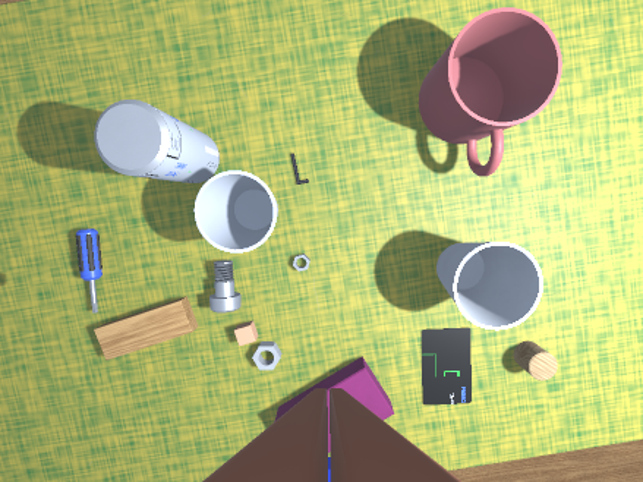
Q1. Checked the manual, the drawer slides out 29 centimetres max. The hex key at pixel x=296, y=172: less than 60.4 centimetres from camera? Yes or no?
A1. yes

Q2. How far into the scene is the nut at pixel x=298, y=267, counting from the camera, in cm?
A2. 41

